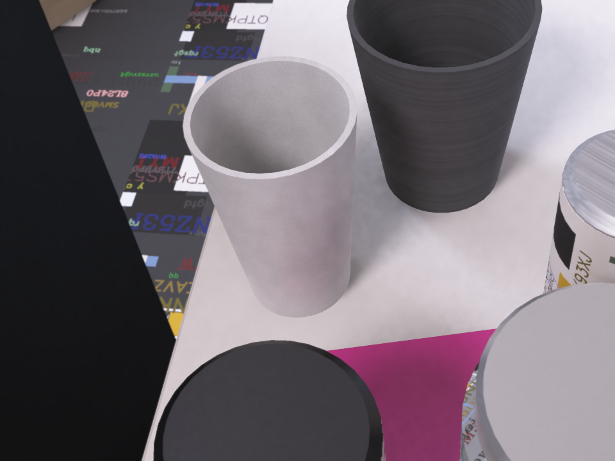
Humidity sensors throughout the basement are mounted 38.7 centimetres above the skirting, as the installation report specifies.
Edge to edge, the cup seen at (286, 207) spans 6.5 centimetres.
